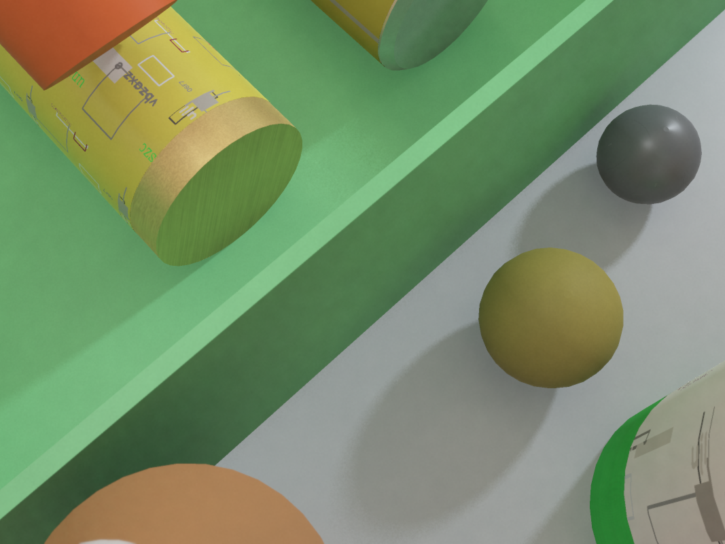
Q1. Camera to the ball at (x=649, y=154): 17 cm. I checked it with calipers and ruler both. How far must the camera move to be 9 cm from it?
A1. 8 cm

